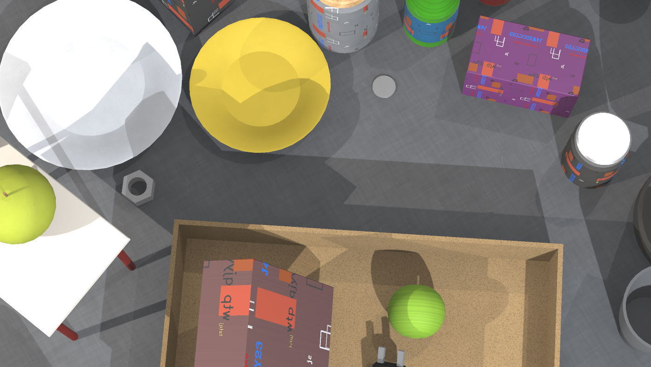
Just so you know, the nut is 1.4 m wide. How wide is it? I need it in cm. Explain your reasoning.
1.4 m can't be right, so I'll go by the picture.
Distance from the camera ≈ 155.2 cm
Edge pixels: (123, 194), (154, 181)
Size in pixels = sqrt((154 - 123)^2 + (194 - 181)^2) = 34 px
Focal length ≈ 1440 px
True size = distance from the camera * size in pixels / focal length = 155.2 * 34 / 1440 = 3.7 cm
